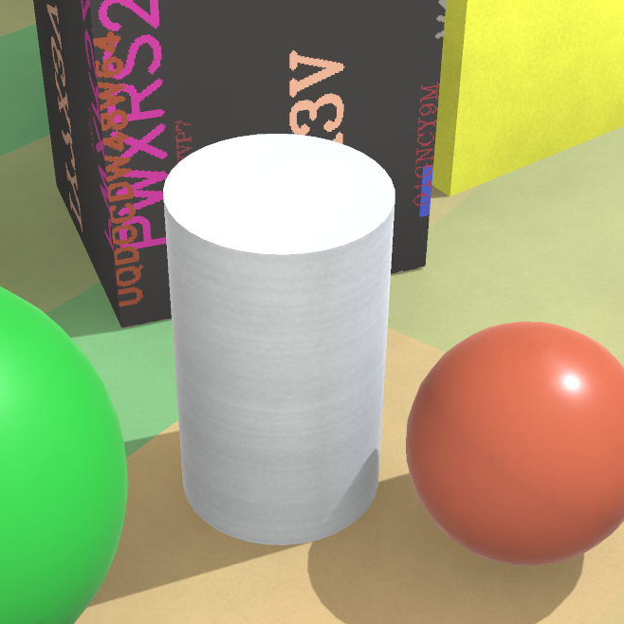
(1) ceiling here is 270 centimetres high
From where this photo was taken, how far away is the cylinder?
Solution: 21.7 centimetres.
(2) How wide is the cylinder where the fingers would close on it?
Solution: 3.6 centimetres.
